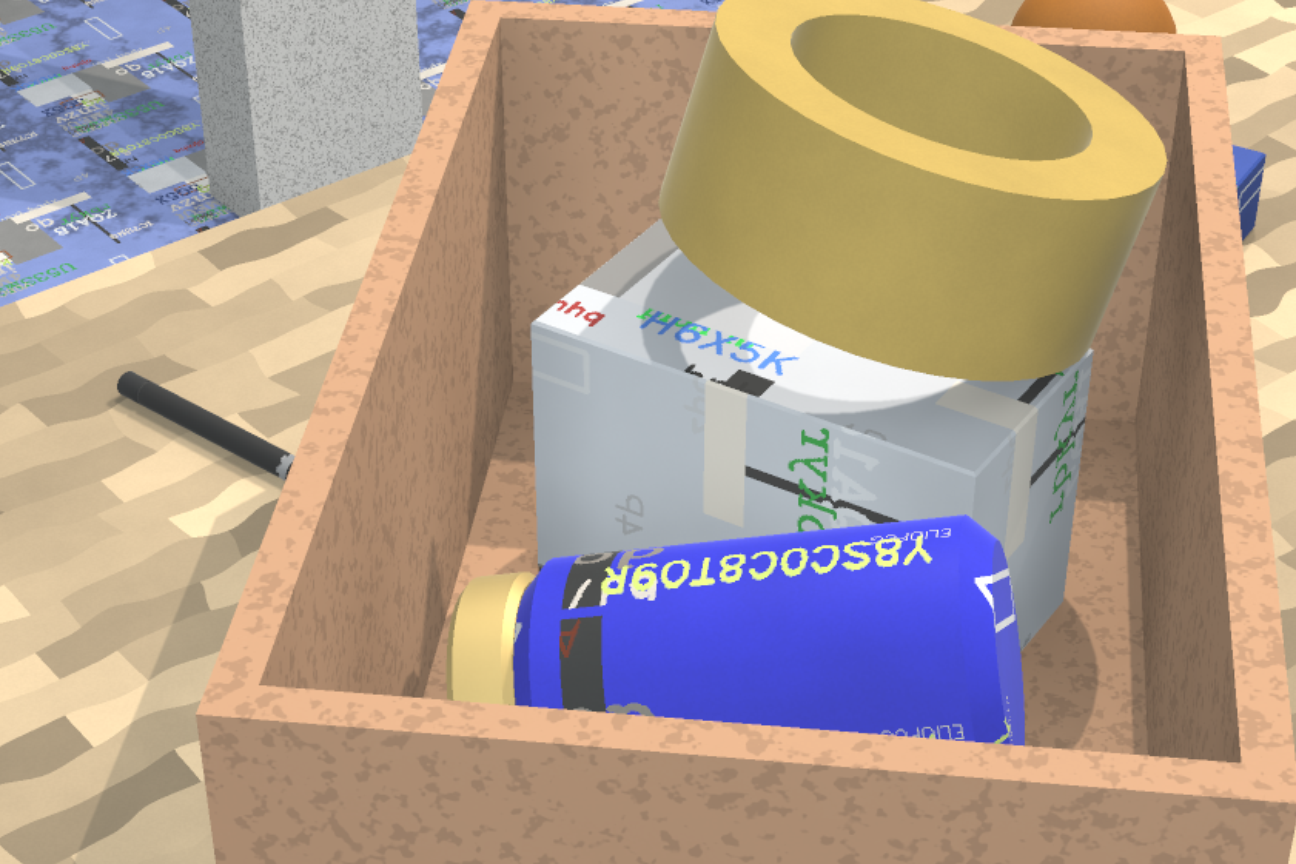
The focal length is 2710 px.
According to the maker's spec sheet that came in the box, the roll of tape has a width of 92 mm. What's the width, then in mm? 92 mm
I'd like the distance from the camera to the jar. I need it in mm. 475 mm
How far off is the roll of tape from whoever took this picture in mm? 510 mm
